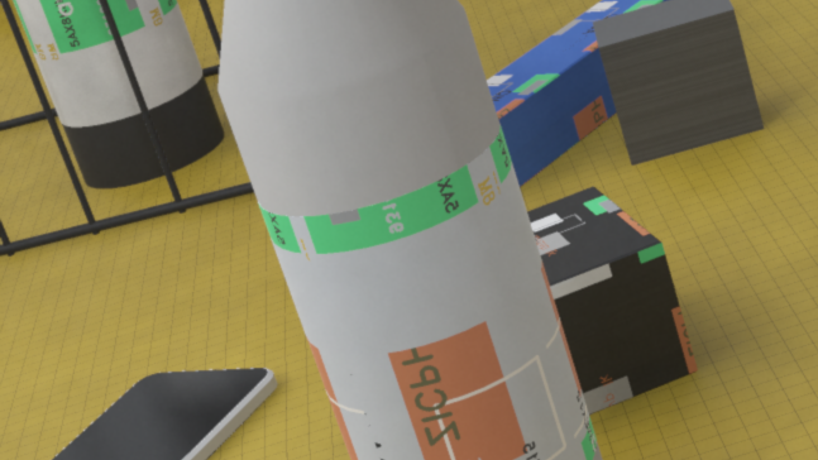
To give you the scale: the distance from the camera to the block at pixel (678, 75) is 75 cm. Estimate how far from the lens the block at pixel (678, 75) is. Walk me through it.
Depth: about 75.0 cm (as stated)
There's nothing to calculate: the depth is 75.0 cm.
